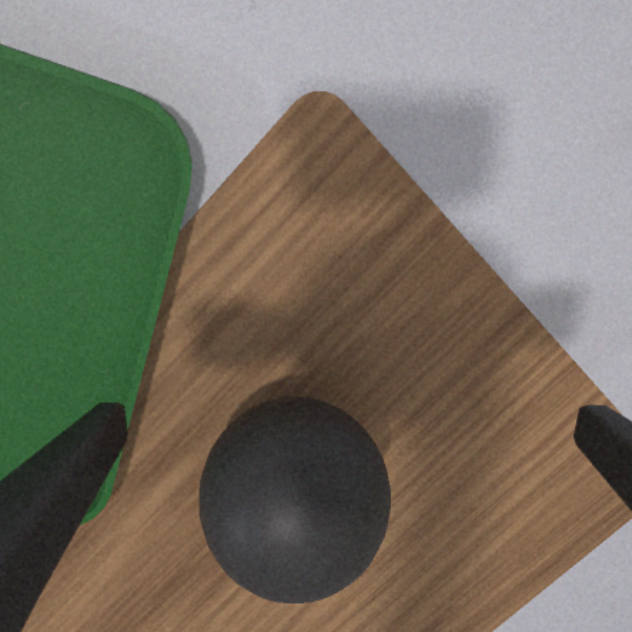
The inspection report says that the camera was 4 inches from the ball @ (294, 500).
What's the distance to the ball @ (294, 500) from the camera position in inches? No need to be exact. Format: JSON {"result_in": 4}
